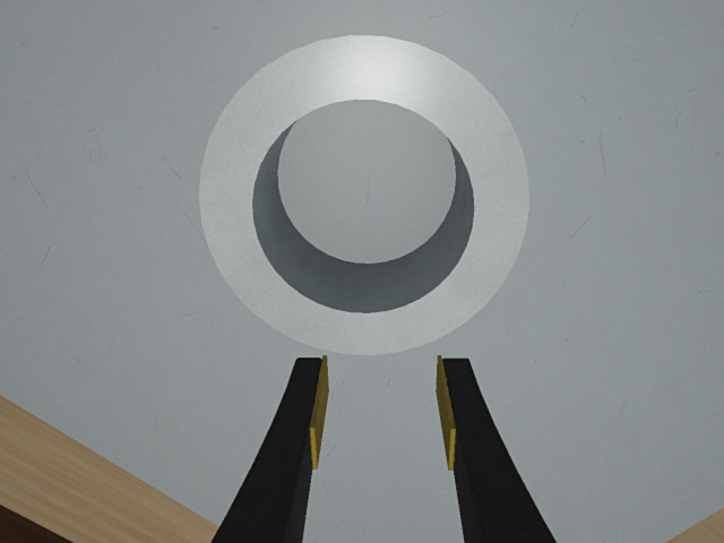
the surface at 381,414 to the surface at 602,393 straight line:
0.112m
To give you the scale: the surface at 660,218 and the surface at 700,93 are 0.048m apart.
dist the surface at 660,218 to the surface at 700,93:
0.048m
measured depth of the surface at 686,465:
0.259m
